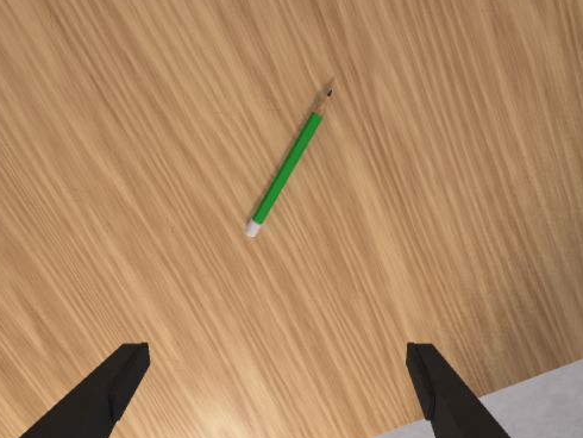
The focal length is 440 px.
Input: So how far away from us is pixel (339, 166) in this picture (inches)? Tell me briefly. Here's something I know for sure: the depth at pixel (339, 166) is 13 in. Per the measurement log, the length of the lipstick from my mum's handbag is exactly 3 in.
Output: 13 in, as you mentioned.
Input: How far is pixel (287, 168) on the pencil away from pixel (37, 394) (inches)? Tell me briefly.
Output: It comes to 12 in.
